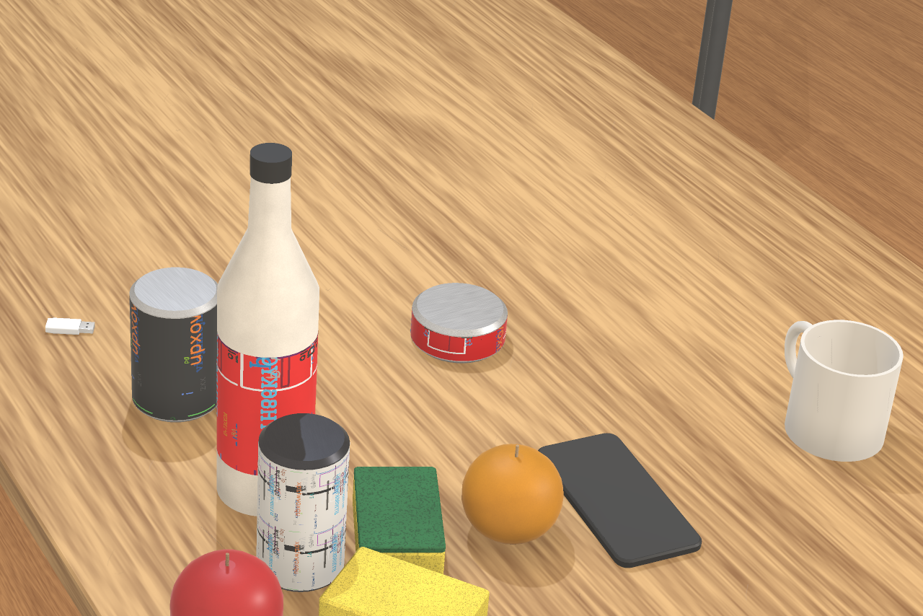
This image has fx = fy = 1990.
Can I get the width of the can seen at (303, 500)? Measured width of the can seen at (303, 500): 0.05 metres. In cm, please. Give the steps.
Actual size = 5.0 cm (from the question)
There's nothing to calculate: the width is 5.0 cm.
